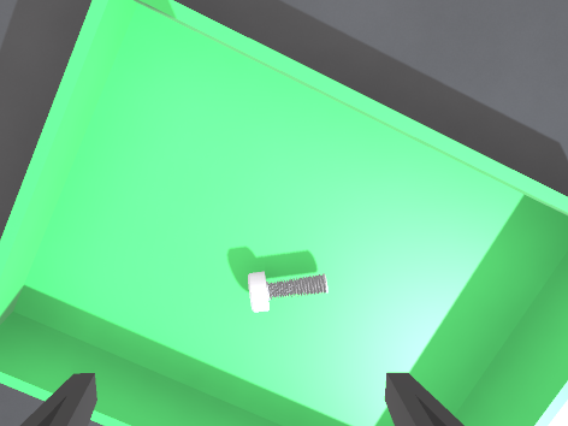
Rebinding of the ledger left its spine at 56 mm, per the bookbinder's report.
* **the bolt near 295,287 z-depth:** 238 mm
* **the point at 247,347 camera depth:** 260 mm
